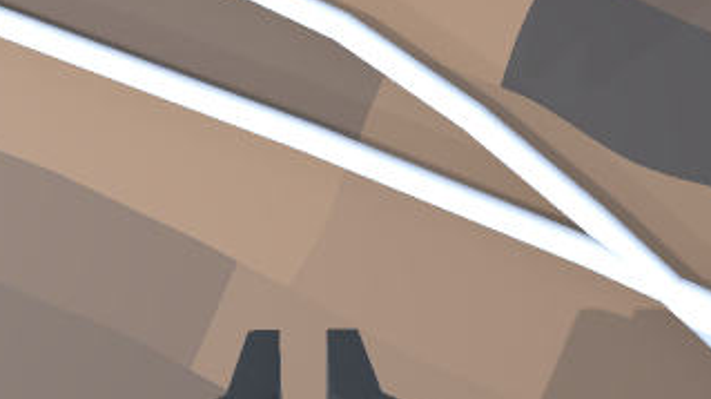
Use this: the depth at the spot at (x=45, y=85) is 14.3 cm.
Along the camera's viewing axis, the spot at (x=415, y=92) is 13.6 cm out.
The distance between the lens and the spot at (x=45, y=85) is 14.3 cm.
